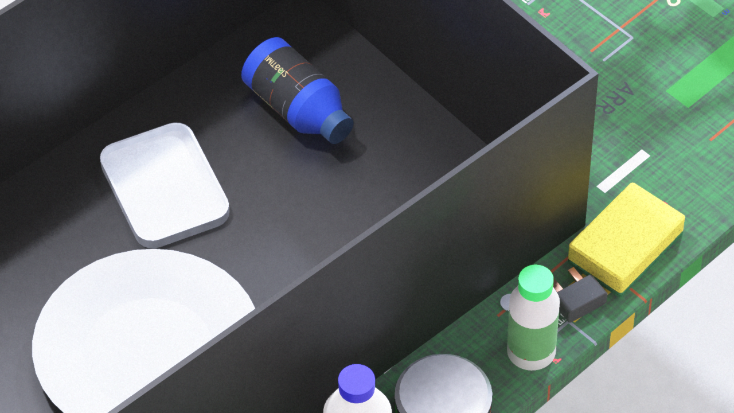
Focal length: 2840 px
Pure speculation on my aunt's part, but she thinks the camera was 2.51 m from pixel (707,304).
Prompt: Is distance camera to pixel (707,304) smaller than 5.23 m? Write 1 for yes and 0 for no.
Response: 1

